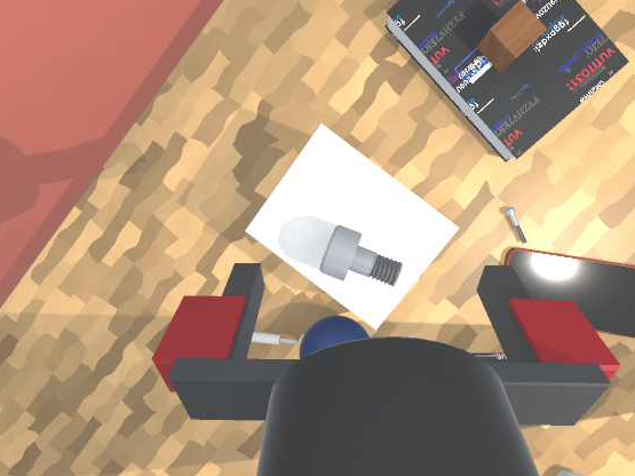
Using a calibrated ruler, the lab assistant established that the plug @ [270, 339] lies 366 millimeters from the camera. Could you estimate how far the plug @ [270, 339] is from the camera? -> 366 millimeters
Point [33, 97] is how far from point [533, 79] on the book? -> 453 millimeters
